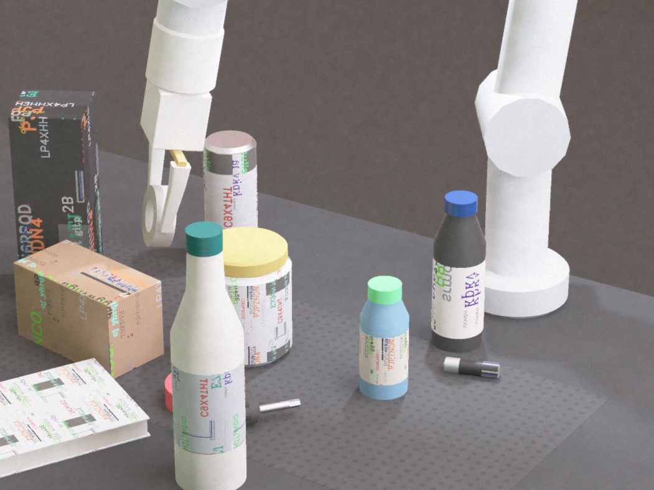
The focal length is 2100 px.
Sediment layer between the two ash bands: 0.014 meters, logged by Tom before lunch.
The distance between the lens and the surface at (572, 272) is 3.66 meters.
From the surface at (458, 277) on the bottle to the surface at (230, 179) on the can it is 0.27 meters.
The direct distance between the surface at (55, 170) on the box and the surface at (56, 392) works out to 0.24 meters.
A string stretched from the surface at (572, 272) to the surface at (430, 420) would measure 1.84 meters.
